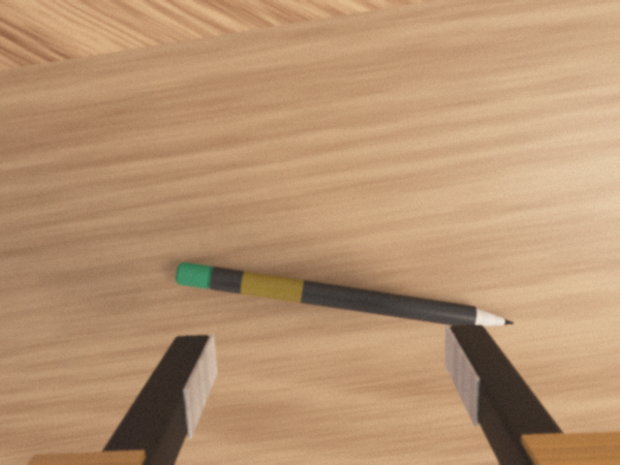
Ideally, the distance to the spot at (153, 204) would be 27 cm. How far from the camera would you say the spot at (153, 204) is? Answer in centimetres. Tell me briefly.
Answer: The z-distance from the camera to the spot at (153, 204) is 19.5 cm.
